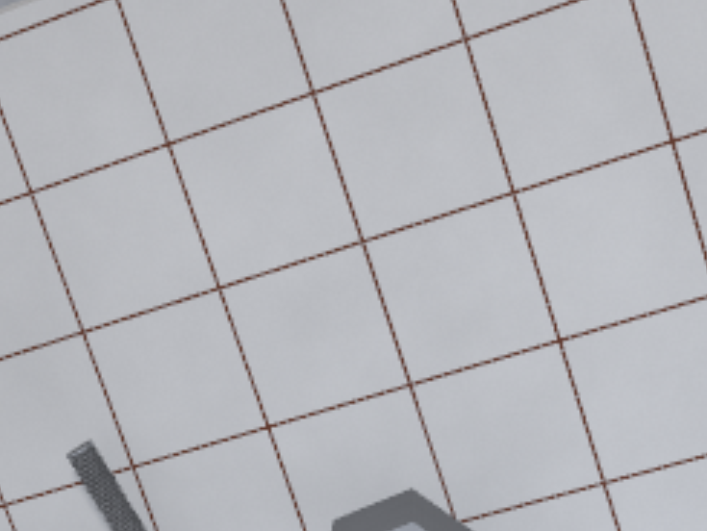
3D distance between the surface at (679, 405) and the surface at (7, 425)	17.2 centimeters
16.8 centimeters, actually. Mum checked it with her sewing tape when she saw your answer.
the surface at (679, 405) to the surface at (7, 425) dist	16.8 centimeters
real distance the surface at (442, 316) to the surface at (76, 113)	10.2 centimeters
